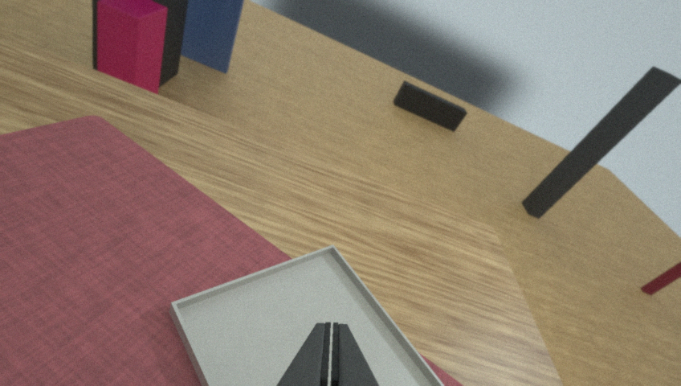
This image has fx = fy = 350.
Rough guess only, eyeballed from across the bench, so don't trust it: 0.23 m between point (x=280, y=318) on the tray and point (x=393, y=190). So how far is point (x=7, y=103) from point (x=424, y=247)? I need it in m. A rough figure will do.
Looks like 0.44 m.

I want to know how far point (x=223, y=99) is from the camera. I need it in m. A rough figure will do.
Point (x=223, y=99) sits about 2.19 m away.

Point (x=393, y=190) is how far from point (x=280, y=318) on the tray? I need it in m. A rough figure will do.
I get 0.27 m.

